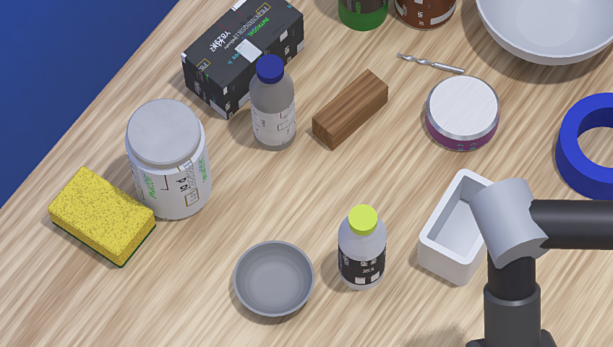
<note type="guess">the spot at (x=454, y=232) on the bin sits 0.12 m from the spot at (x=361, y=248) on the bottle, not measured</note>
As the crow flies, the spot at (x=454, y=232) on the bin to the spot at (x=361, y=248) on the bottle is 0.16 m.
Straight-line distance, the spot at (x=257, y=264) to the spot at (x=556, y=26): 0.46 m.
